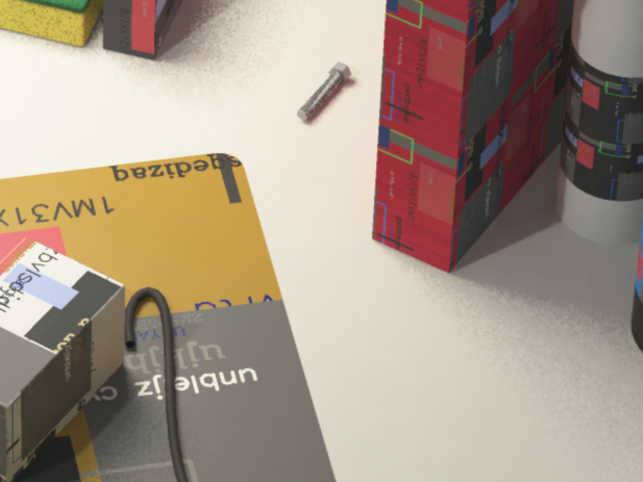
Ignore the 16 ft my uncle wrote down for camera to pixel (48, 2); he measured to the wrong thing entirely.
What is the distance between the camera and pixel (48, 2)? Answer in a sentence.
The camera is 11.8 ft from pixel (48, 2).
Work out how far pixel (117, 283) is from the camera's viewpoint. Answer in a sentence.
It's 11 ft away.
